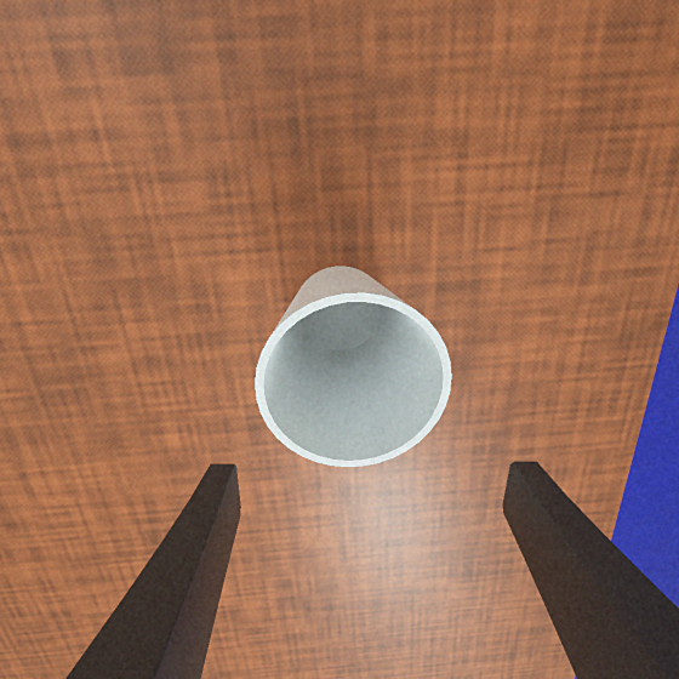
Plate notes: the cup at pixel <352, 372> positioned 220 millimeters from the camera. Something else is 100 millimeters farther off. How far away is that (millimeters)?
320 millimeters
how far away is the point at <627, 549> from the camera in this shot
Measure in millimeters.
1719 millimeters
